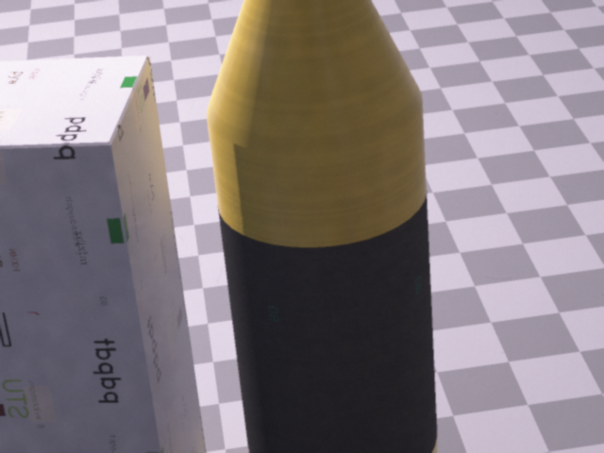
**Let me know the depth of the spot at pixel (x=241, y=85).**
around 49.1 cm

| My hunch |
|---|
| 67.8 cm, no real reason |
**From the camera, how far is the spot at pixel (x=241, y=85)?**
around 49.1 cm

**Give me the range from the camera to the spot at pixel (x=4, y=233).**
around 47.2 cm

